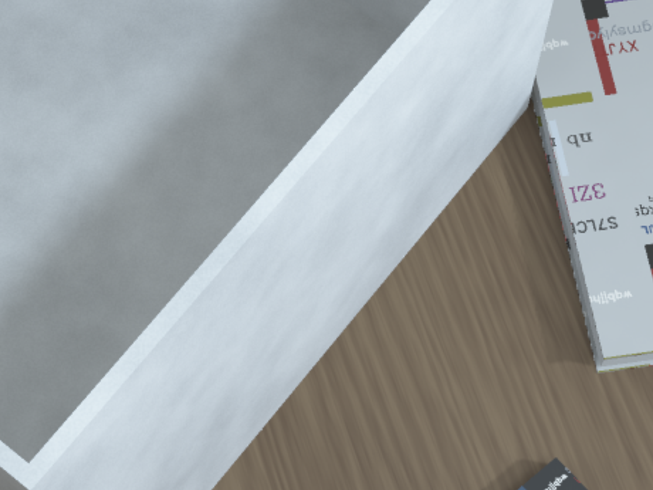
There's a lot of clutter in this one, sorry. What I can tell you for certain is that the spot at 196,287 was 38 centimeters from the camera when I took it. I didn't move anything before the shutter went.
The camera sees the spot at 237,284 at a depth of 40 centimeters.
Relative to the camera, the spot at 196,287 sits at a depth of 38 centimeters.
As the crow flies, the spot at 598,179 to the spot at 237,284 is 17.8 centimeters.
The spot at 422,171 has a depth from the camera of 49.1 centimeters.
